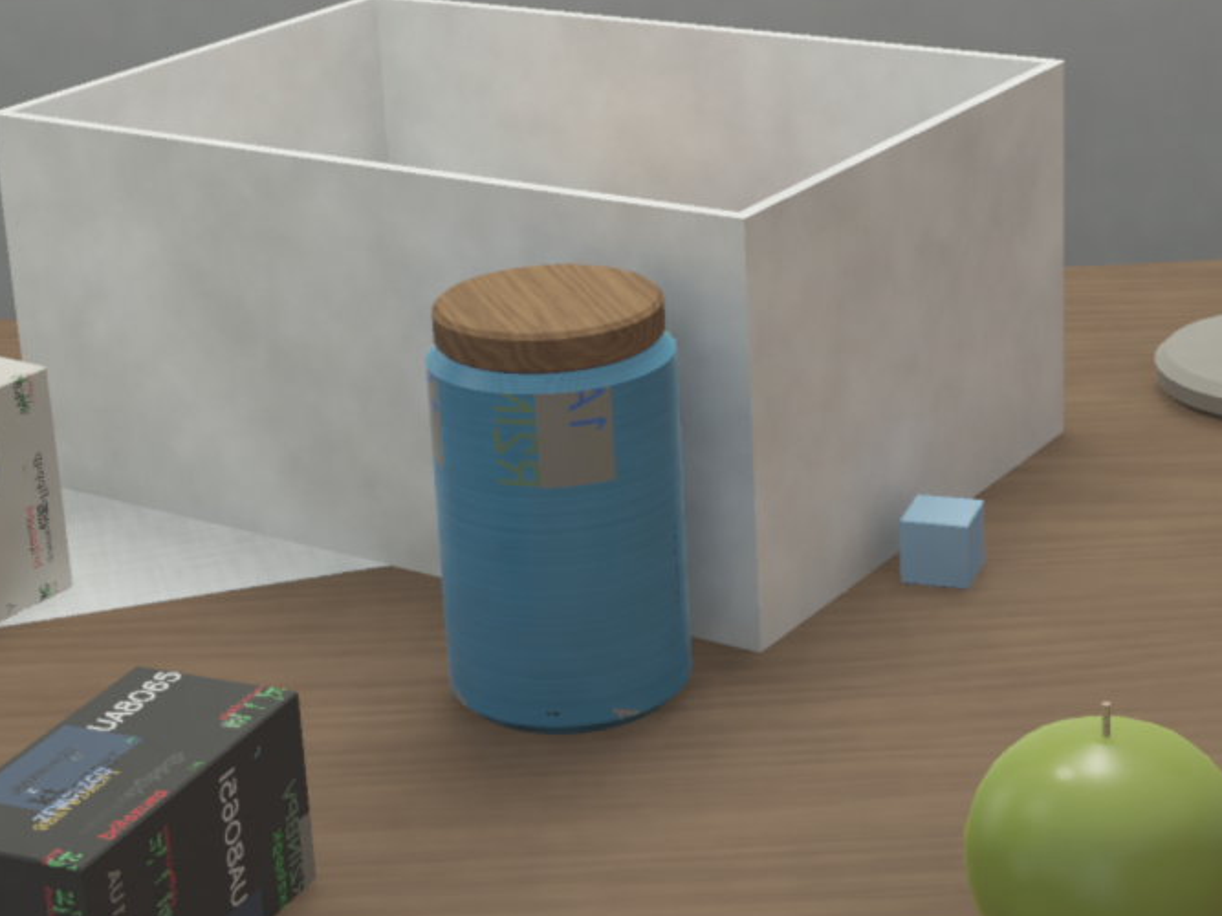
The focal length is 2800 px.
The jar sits 96.1cm from the camera.
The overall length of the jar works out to 16.6cm.
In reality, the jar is 8.7cm wide.
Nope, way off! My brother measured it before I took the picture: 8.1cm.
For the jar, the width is 8.1cm.
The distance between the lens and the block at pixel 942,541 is 102.1cm.
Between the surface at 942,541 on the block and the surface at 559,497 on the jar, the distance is 18.5cm.
